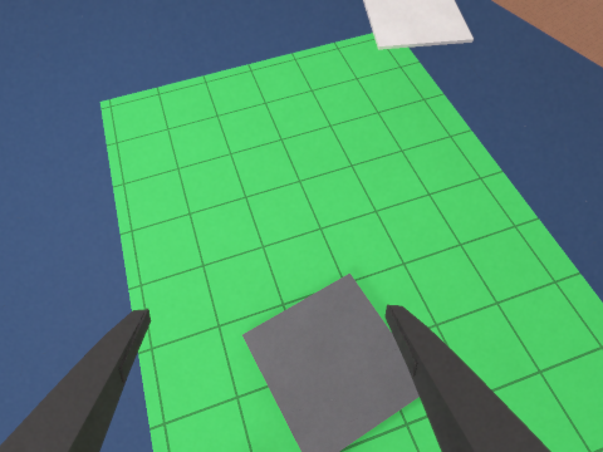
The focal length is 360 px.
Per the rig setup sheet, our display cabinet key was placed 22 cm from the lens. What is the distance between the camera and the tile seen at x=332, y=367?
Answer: 26 cm
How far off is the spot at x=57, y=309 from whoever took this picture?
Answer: 27.4 cm
